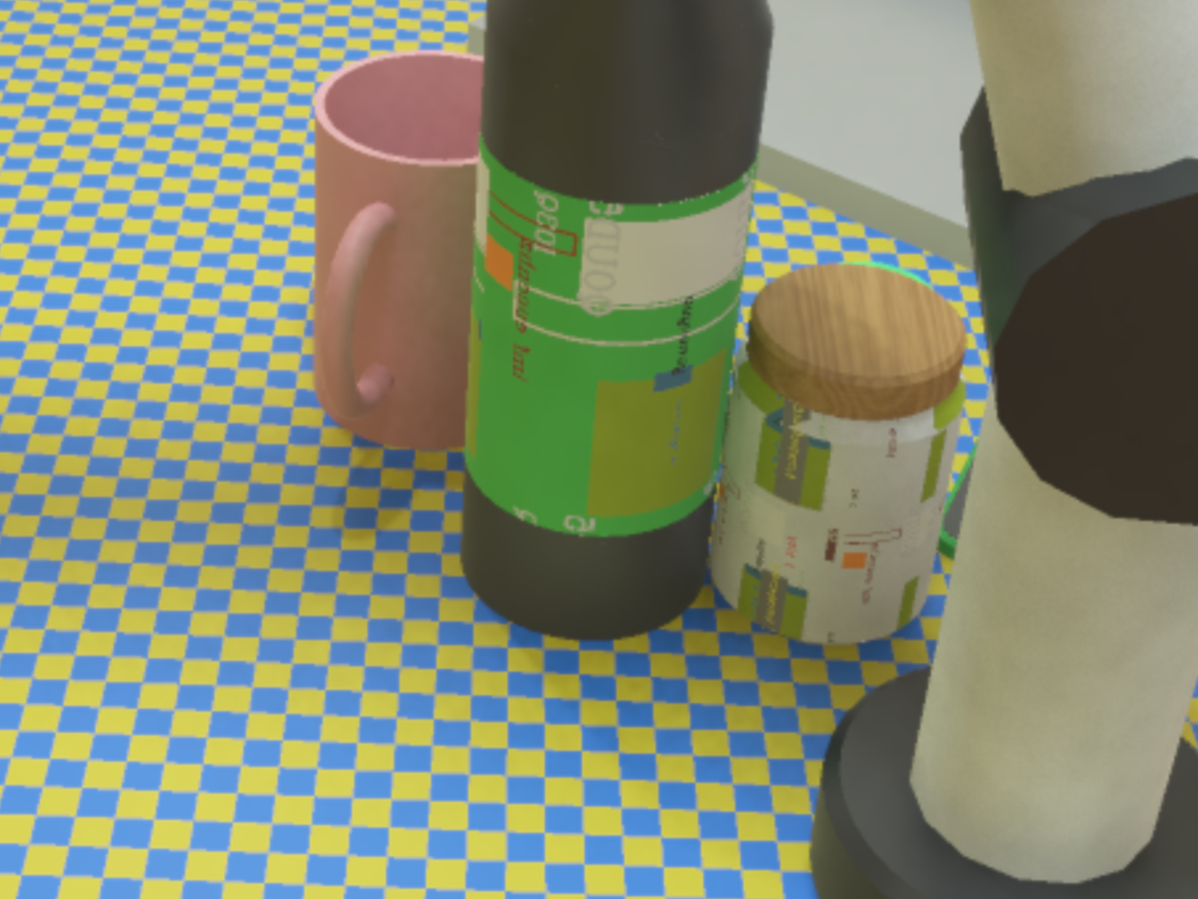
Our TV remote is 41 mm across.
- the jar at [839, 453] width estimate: 63 mm.
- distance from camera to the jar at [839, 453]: 632 mm.
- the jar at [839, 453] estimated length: 111 mm.
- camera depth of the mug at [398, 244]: 704 mm.
